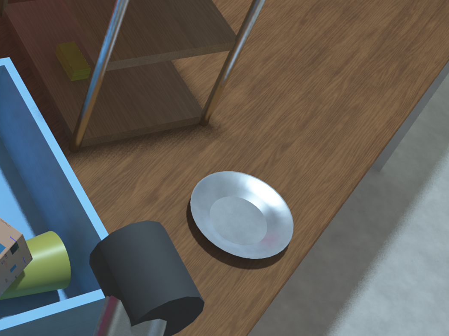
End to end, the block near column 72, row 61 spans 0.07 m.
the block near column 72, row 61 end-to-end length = 0.07 m
